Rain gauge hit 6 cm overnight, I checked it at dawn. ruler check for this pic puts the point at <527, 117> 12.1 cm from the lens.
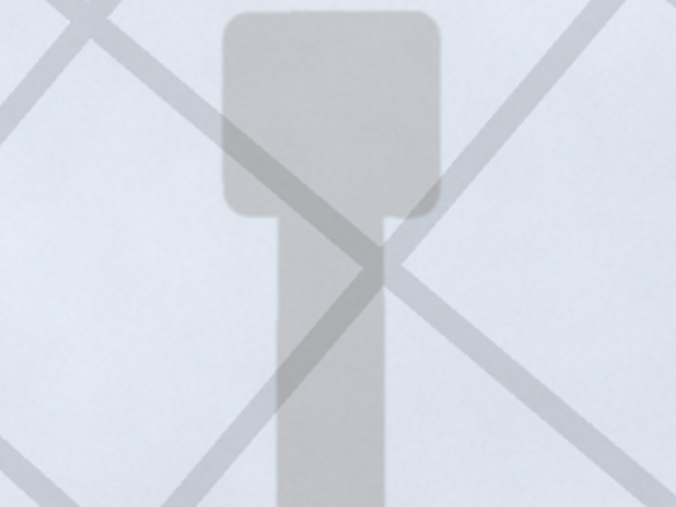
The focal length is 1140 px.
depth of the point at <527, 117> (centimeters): 12.1
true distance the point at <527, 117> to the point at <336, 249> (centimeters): 2.4
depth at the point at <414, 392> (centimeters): 11.9
